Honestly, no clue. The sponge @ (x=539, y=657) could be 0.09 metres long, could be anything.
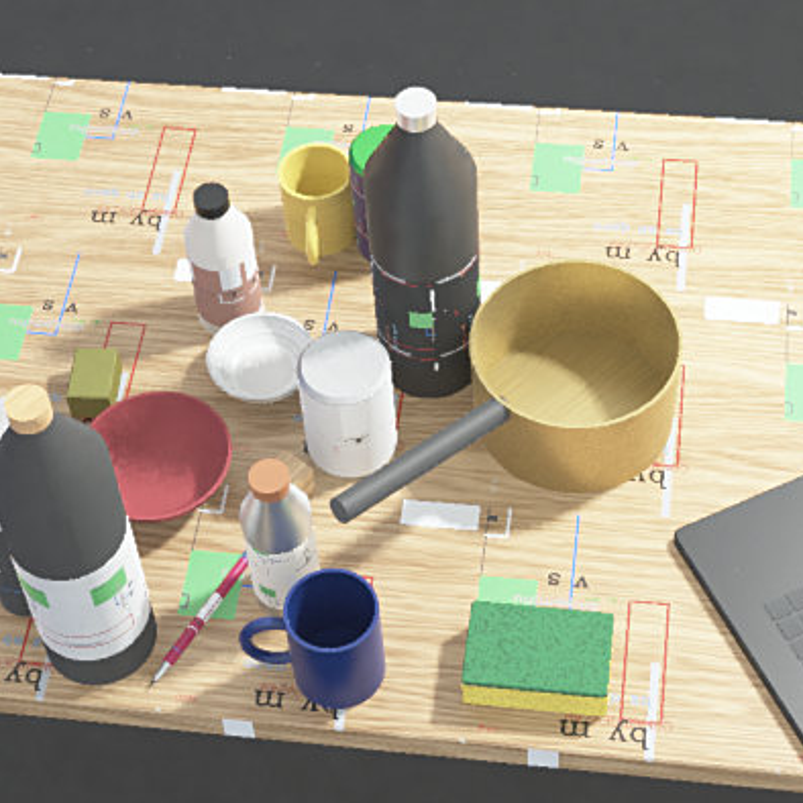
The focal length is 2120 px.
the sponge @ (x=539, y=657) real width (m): 0.08
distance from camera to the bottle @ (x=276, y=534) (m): 1.57
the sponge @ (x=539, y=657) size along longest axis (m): 0.11
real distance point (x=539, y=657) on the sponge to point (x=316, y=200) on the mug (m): 0.46
